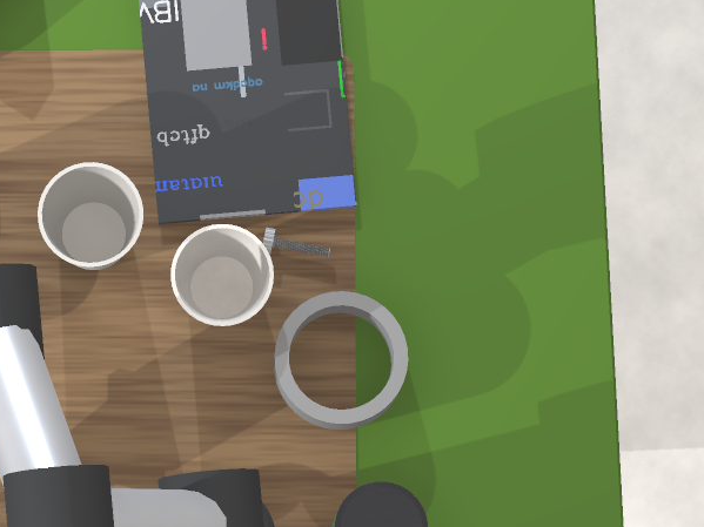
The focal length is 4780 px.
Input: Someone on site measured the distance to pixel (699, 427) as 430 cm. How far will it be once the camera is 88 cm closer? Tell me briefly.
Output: Going by the figure you gave, it's 342 cm.
